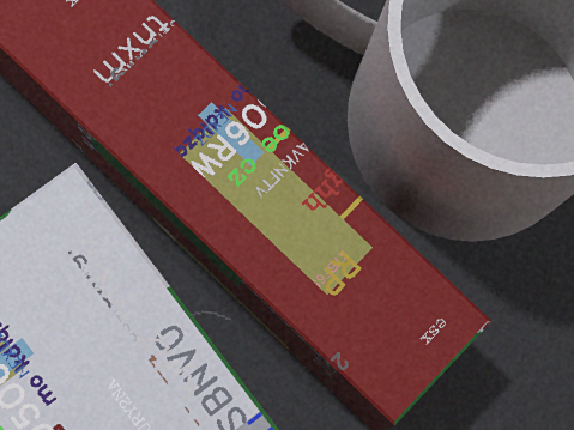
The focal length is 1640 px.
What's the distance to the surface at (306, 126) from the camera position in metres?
roughly 0.468m
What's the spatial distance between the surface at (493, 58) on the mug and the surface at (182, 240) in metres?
roughly 0.105m
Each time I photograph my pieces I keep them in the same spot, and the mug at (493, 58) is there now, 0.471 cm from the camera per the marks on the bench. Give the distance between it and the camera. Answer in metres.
0.471 cm can't be right. It looks like about 0.471m.
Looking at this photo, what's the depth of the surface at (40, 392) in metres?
roughly 0.295m
